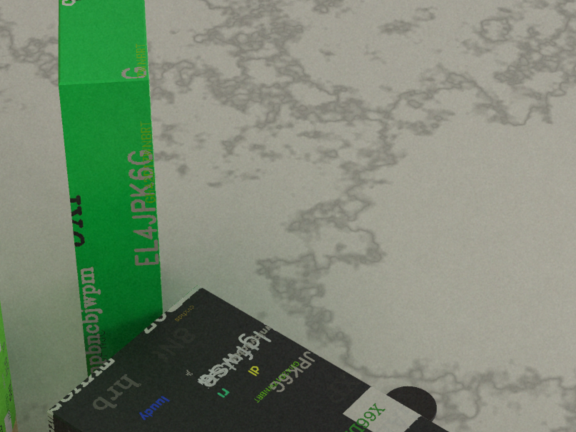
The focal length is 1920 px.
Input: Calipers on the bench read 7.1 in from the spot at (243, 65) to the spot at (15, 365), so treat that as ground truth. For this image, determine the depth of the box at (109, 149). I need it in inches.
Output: About 22.3 in.
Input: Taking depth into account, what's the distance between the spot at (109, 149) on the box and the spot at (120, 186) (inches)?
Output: About 0.6 in.
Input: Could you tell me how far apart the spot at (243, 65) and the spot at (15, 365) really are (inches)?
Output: 7.1 in.
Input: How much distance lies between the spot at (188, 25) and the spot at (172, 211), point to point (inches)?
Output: About 4.5 in.
